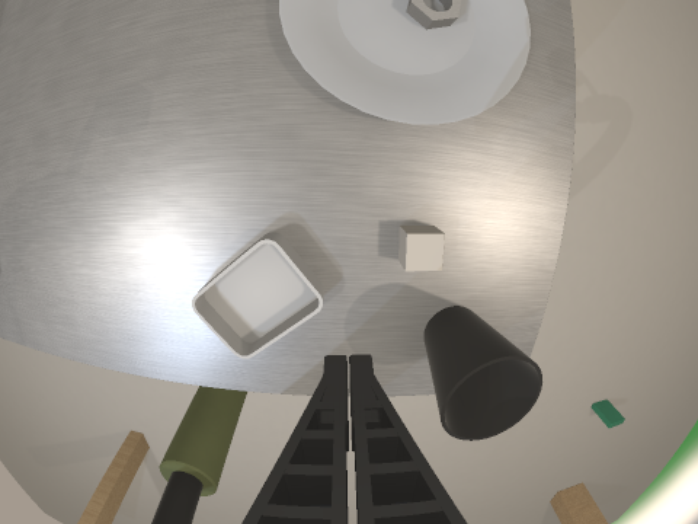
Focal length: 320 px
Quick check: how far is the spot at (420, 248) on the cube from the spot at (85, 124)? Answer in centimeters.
33.7 centimeters
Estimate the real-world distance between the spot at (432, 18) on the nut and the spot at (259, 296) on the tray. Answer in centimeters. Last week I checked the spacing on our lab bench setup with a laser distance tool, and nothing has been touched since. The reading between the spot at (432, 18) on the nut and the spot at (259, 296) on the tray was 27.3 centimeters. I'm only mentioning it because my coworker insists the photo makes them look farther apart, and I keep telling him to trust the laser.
27.3 centimeters
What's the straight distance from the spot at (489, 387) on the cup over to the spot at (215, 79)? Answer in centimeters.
35.3 centimeters
